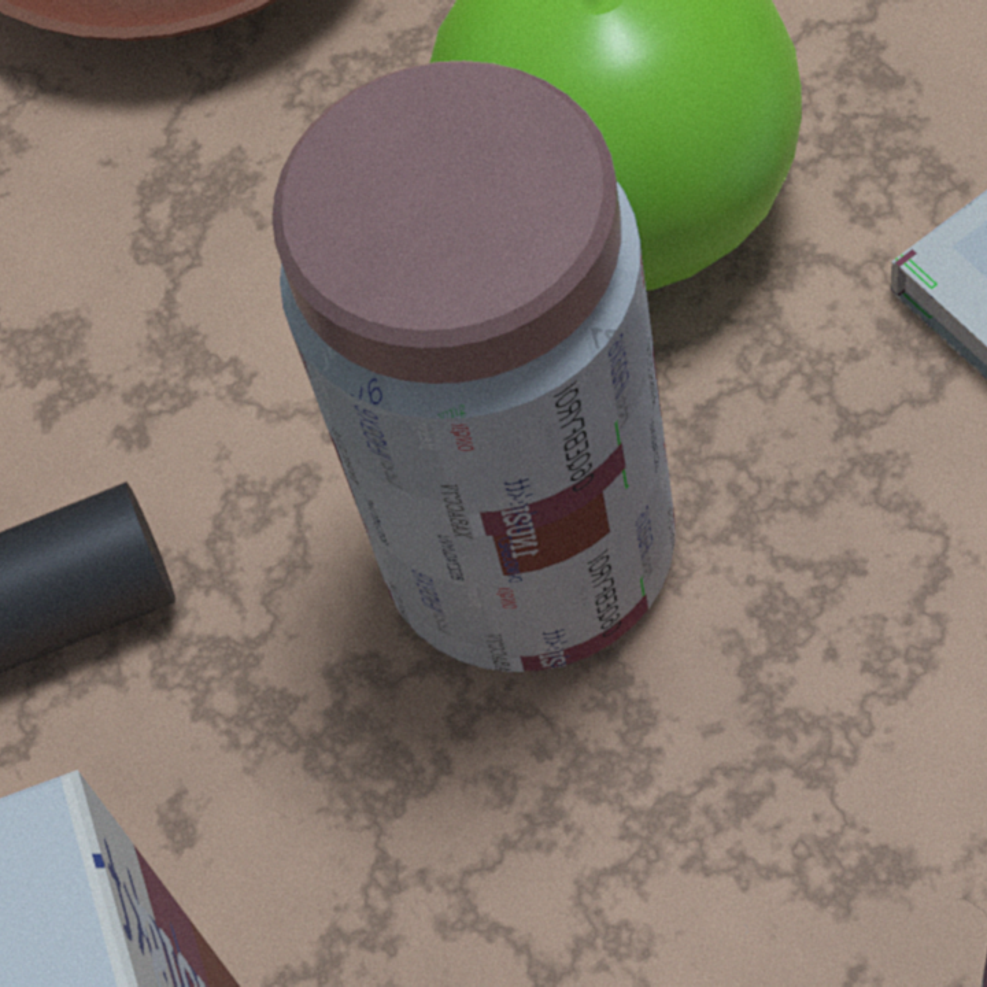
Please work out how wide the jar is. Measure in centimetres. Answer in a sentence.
I'd say 5.8 cm.
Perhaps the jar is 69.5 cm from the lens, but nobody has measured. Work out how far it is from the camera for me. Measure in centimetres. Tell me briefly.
Roughly 37.7 cm from the viewpoint.
